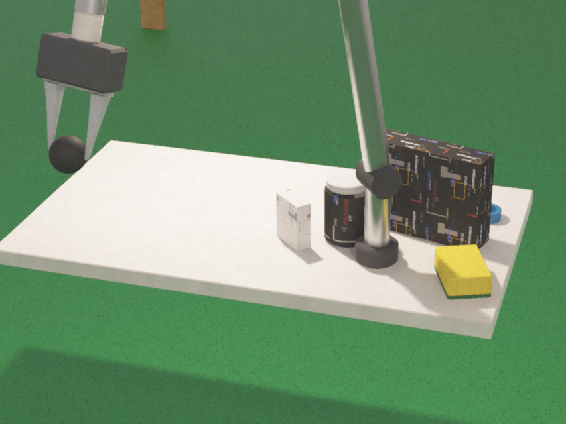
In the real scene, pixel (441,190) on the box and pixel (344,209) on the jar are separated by 0.6 feet, point to point.
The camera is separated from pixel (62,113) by 14.6 feet.
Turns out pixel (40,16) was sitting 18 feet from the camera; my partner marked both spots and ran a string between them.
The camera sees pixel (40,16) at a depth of 18 feet.
